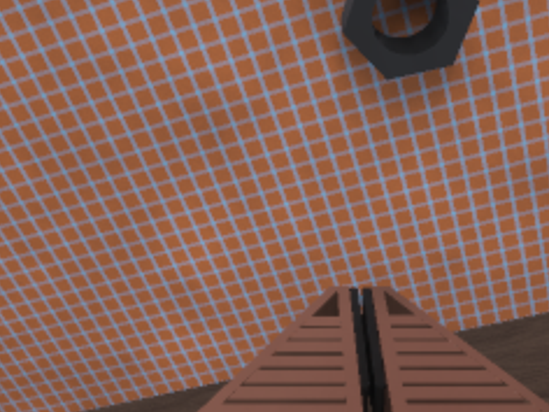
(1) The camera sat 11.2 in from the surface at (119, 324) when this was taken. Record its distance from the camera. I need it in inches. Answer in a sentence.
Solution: The surface at (119, 324) is at a depth of 11.2 in.
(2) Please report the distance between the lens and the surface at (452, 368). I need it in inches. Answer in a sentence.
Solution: The surface at (452, 368) has a depth from the camera of 3.9 in.
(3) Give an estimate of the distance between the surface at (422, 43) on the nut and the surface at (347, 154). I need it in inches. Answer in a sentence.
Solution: The 3D distance between the surface at (422, 43) on the nut and the surface at (347, 154) comes to 2.3 in.
